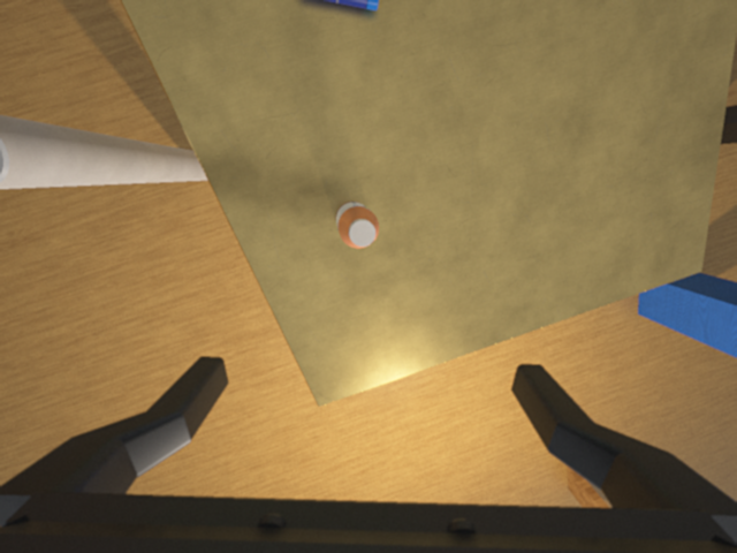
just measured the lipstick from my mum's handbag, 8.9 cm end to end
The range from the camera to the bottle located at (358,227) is 32.1 cm.
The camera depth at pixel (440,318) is 51.9 cm.
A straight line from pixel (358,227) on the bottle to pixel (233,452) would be 166.5 cm long.
